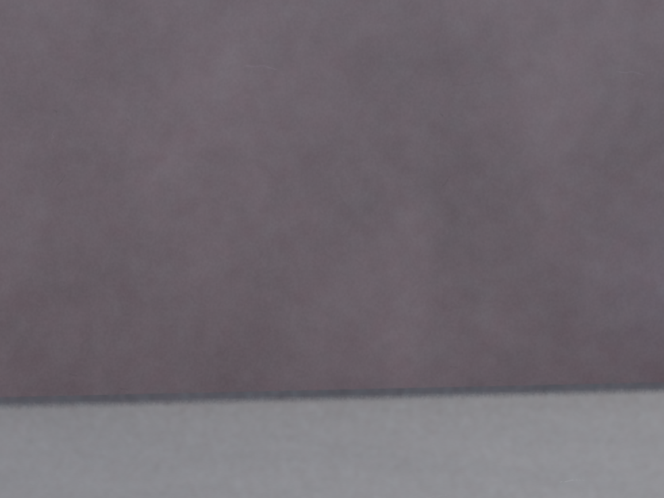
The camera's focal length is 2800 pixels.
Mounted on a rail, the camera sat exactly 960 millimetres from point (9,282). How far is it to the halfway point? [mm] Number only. 480
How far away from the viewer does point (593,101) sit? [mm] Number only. 1022
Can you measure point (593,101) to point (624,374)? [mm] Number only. 102
